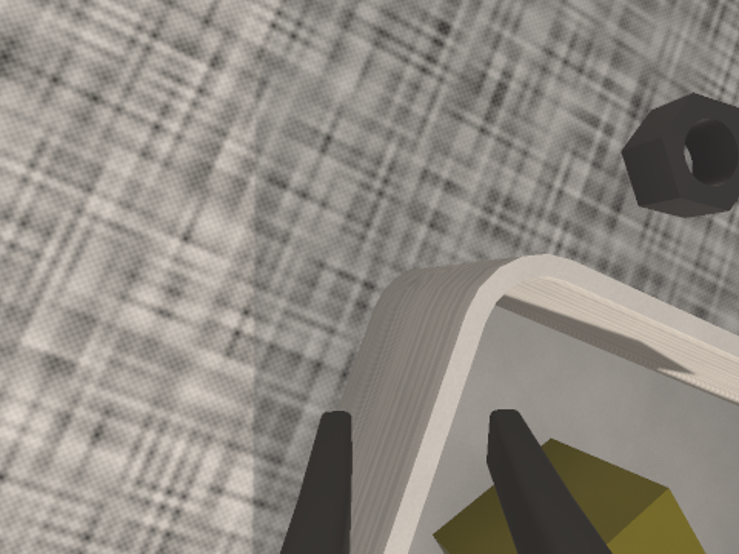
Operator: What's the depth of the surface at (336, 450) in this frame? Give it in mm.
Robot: 90 mm
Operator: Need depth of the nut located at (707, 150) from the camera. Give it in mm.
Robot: 217 mm
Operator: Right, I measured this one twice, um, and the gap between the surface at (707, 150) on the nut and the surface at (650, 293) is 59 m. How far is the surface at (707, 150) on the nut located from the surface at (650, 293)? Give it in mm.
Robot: About 59 mm, going by the photo. Is 59 m a typo?
